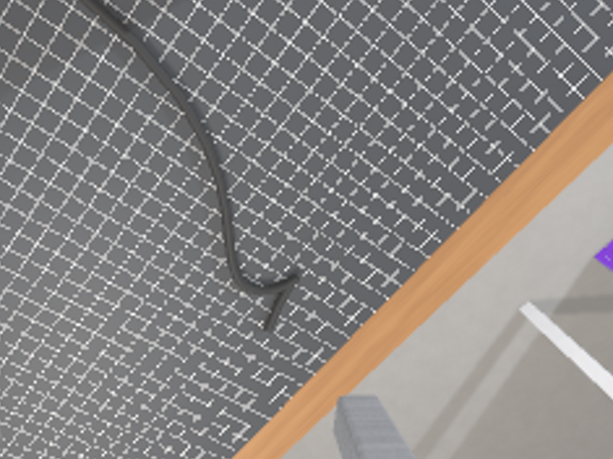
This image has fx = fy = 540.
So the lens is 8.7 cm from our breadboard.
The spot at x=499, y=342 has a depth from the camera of 177.8 cm.
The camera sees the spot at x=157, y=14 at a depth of 24.1 cm.
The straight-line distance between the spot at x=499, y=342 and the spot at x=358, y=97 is 162.8 cm.
